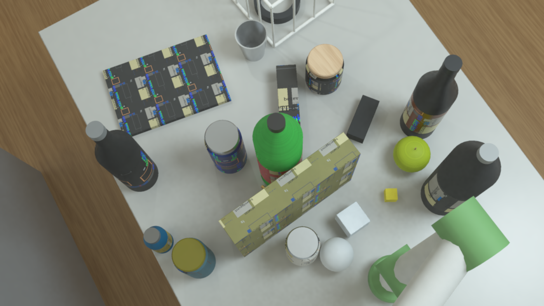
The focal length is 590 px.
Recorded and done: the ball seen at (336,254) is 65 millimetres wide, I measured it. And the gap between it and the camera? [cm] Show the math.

Real size ≈ 6.5 cm (from the question)
Edge pixels: (319, 254), (353, 254)
Size in pixels = 353 - 319 = 34 px
Depth = focal length · real size / size in pixels = 590 · 6.5 / 34 = 112.8 cm
